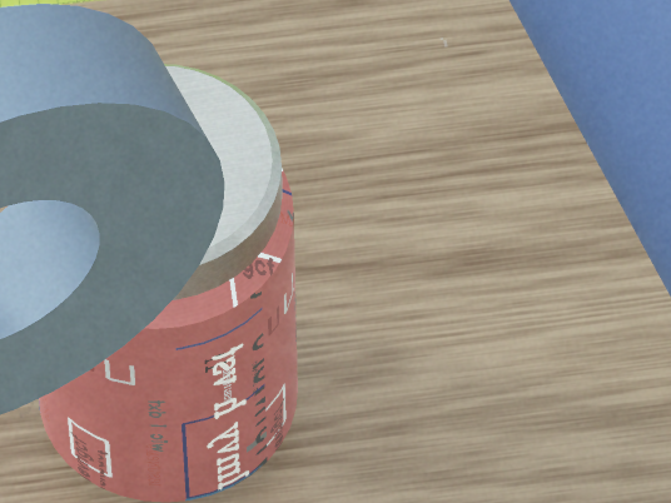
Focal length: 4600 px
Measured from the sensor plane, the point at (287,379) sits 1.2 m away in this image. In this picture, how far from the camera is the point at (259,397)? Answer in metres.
1.187 m

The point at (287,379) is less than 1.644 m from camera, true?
yes

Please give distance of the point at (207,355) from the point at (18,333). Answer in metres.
0.388 m

